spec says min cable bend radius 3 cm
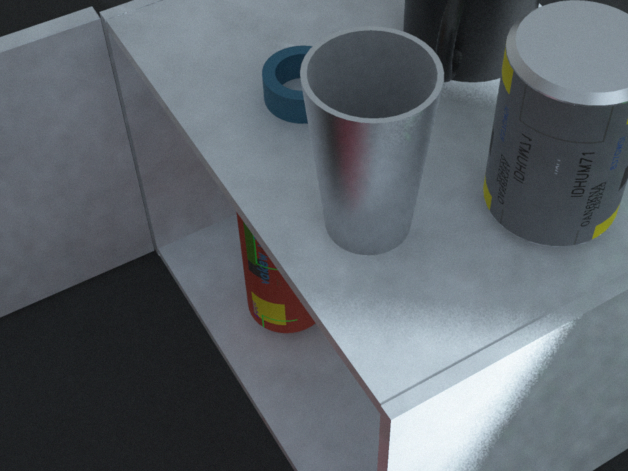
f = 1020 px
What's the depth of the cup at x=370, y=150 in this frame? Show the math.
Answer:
Real span ≈ 5.8 cm
Edge pixels: (308, 126), (426, 153)
Span in the image = sqrt((426 - 308)^2 + (153 - 126)^2) = 121 px
Depth = focal length * real span / span in the image = 1020 * 5.8 / 121 = 48.9 cm
